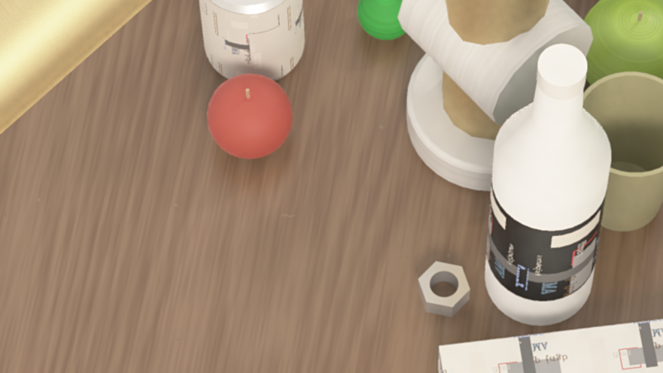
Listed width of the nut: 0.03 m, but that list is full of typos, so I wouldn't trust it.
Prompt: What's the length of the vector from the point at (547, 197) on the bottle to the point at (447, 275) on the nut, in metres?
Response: 0.19 m

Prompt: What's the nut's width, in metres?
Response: 0.04 m

